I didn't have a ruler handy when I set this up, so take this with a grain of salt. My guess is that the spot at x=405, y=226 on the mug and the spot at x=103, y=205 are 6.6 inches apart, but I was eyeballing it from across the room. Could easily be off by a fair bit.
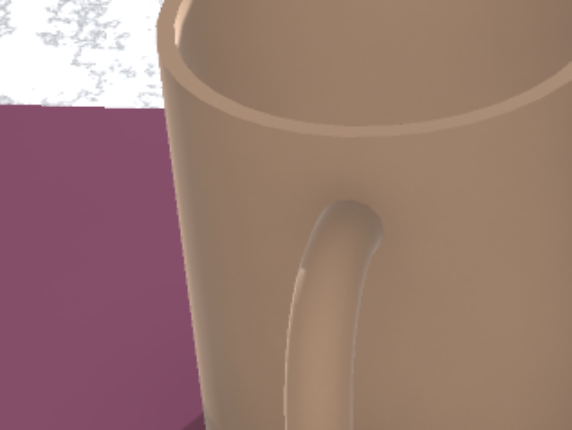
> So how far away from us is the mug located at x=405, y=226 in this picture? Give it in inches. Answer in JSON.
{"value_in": 18.8}
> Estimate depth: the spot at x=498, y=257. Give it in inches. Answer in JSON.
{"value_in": 19}
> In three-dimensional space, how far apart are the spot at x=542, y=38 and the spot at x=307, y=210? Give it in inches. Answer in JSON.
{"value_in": 2.7}
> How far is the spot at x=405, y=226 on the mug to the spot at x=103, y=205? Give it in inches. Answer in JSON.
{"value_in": 5.9}
